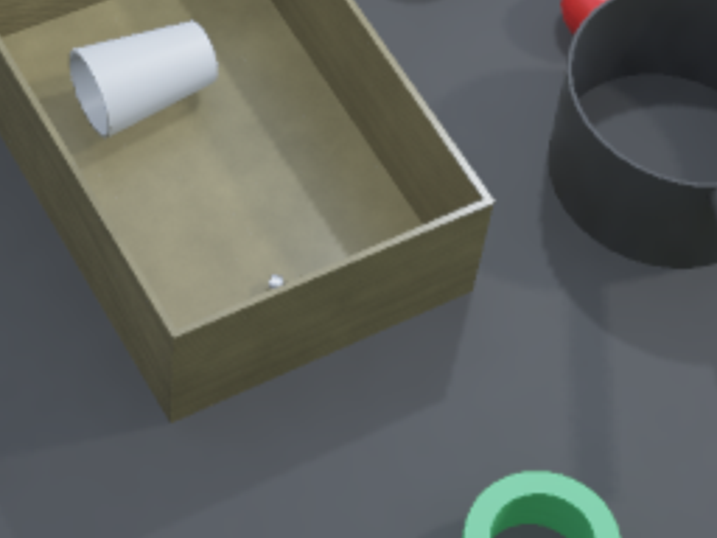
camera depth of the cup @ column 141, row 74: 1.74 m
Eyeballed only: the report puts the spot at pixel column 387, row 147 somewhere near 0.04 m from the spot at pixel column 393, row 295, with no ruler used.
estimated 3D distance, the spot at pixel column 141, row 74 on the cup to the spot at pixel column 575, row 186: 0.35 m
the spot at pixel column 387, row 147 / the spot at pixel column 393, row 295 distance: 0.15 m
